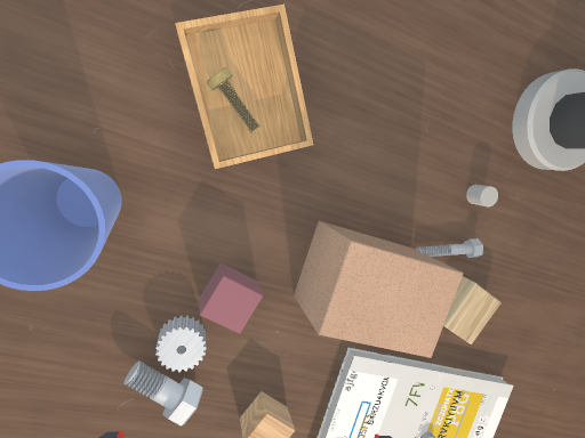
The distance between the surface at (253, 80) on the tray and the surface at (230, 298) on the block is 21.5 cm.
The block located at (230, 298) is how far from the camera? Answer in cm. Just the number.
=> 37.8
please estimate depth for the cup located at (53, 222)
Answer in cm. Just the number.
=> 34.5
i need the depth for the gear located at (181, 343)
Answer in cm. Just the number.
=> 39.3
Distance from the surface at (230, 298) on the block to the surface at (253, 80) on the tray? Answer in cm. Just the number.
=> 21.5
